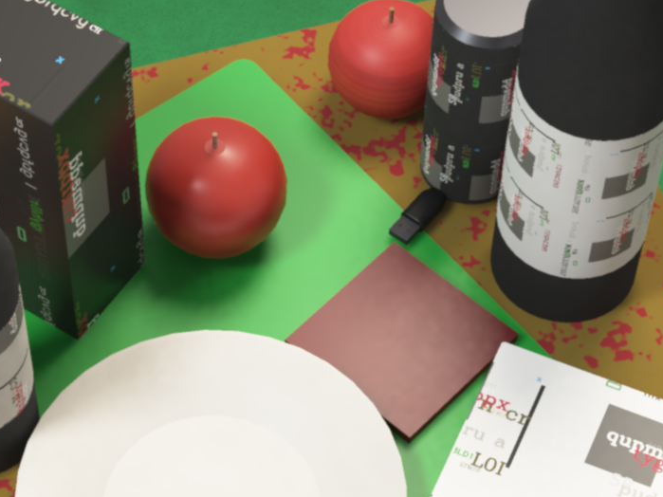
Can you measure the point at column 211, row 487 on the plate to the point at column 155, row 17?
Just about 146.2 centimetres.
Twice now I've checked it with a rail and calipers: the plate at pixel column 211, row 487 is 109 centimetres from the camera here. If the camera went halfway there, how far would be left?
It works out to 54.5 centimetres.
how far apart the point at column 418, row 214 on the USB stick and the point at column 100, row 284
I get 17.3 centimetres.
